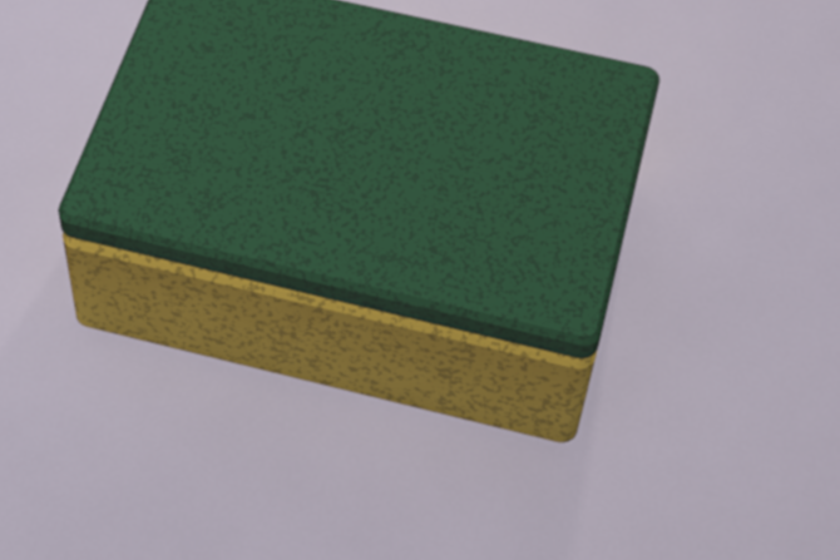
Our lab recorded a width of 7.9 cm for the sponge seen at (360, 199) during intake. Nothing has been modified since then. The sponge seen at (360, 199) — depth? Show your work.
True size = 7.9 cm (from the question)
Endpoints: (89, 135), (618, 257)
Apparent size = sqrt((618 - 89)^2 + (257 - 135)^2) = 543 px
Focal length ≈ 1970 px
Distance = focal length * true size / apparent size = 1970 * 7.9 / 543 = 28.7 cm
